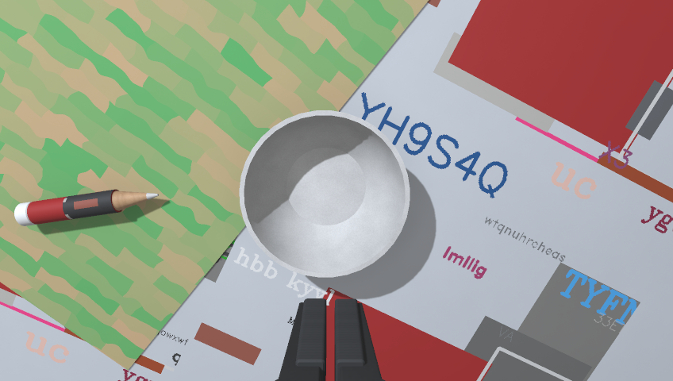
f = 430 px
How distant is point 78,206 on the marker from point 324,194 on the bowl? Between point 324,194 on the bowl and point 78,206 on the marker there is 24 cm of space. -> 24 cm.
